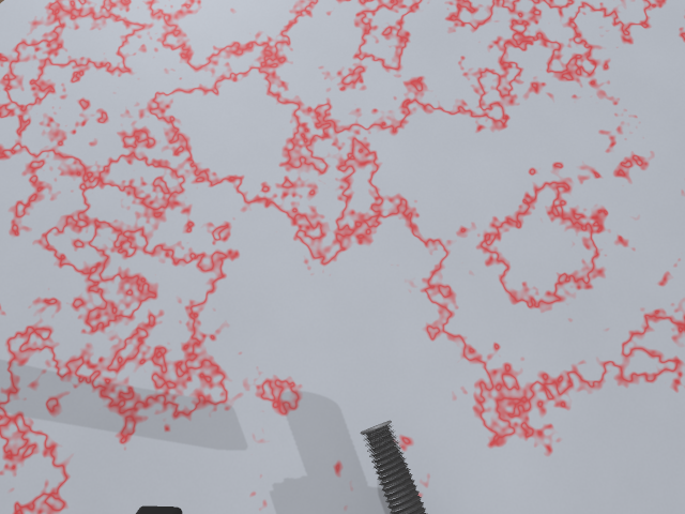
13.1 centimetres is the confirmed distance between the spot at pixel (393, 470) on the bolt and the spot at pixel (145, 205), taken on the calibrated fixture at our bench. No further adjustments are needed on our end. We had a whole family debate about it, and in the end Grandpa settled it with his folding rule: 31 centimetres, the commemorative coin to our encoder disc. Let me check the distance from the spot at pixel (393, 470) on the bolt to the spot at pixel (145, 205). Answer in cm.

13.1cm.

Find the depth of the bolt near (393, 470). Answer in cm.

20.5cm.

